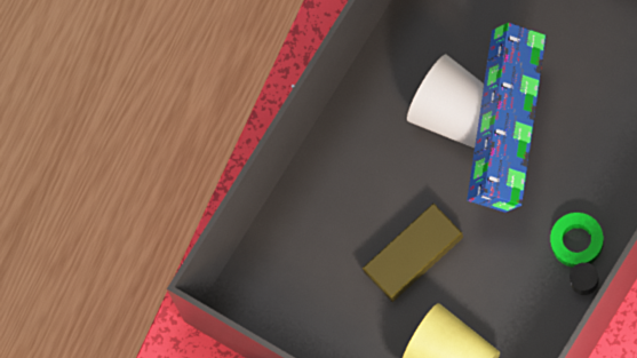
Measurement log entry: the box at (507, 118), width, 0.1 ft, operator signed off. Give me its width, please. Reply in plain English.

No need to estimate: it's 0.1 ft.

